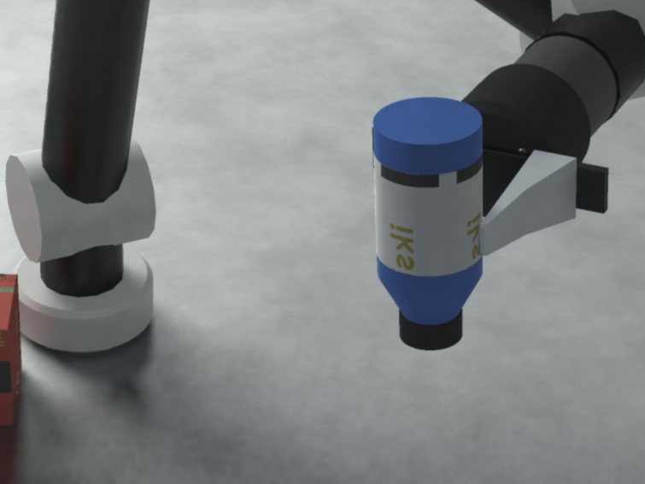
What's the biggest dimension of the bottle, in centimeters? around 11.9 cm
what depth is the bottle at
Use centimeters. around 103.8 cm
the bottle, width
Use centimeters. around 4.7 cm
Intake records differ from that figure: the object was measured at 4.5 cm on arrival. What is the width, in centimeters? 4.5 cm
